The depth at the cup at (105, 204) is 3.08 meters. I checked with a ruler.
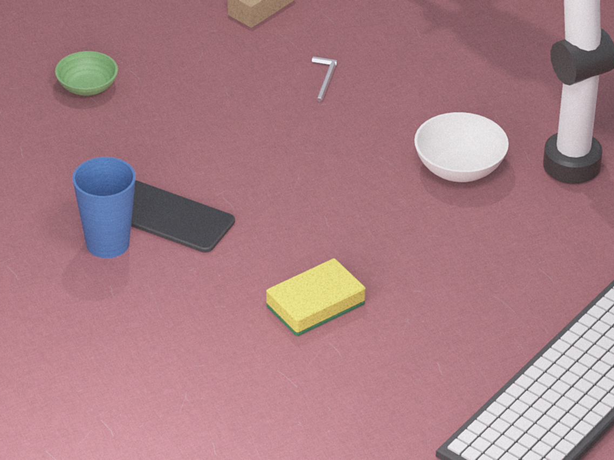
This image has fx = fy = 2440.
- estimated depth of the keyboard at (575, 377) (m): 2.98
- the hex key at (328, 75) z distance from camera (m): 3.44
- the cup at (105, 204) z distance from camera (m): 3.08
